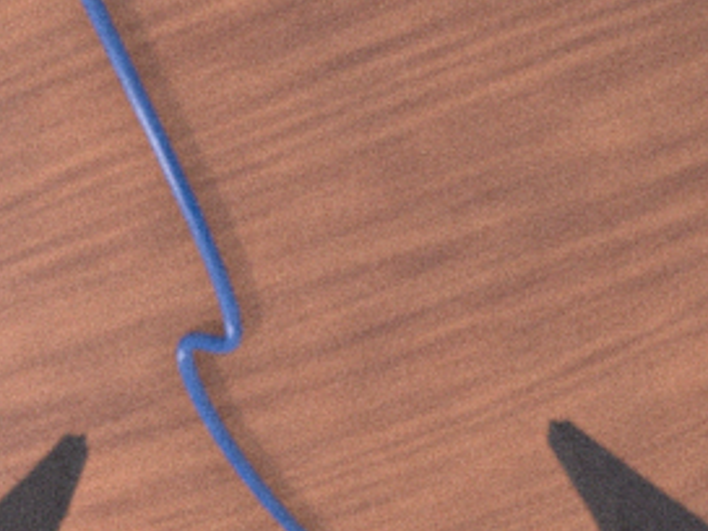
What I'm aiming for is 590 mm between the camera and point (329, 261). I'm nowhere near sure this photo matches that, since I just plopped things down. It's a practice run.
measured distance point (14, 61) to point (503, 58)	172 mm
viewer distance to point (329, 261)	276 mm
